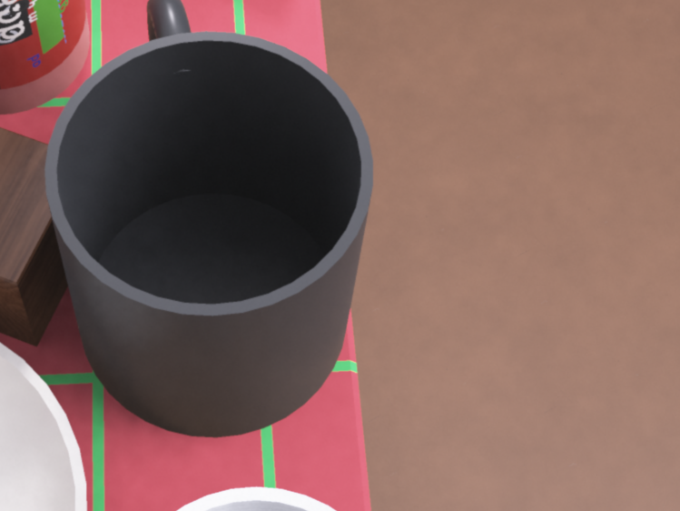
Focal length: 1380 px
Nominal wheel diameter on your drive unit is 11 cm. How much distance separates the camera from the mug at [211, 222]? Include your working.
Physical size ≈ 11.6 cm
Edge pixels: (162, 428), (235, 32)
Size in the image = sqrt((235 - 162)^2 + (428 - 32)^2) = 403 px
Depth = focal length * physical size / size in the image = 1380 * 11.6 / 403 = 39.7 cm
